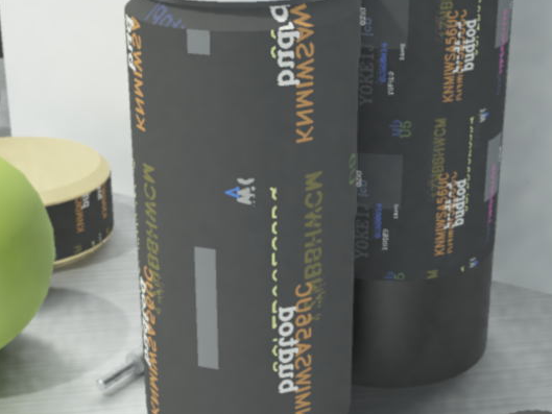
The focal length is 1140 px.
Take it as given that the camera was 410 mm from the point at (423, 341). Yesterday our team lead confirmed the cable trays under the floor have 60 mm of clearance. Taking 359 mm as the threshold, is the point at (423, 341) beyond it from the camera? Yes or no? yes
